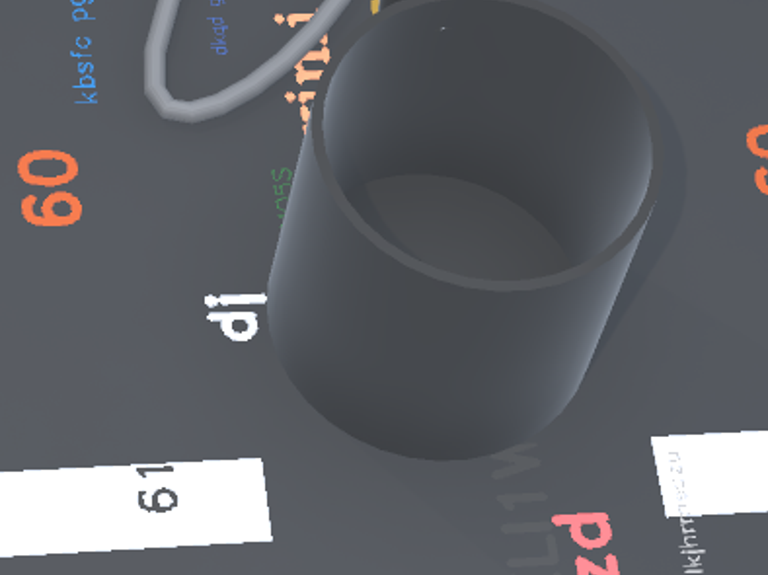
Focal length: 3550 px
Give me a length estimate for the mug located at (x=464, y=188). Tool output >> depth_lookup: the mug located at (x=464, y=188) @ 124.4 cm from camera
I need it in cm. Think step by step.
Depth = 124.4 cm (as stated)
Endpoints: (363, 442), (543, 2)
Size in the image = sqrt((543 - 363)^2 + (442 - 2)^2) = 475 px
Real size = depth * size in the image / focal length = 124.4 * 475 / 3550 = 16.6 cm
